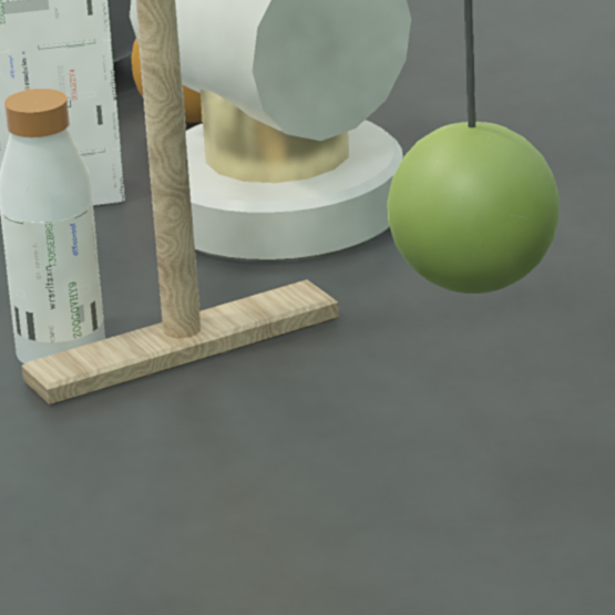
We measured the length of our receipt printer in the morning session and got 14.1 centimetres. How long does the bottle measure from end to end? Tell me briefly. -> Roughly 12.9 centimetres.
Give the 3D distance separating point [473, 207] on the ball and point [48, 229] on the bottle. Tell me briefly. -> Straight line: 34.3 centimetres.
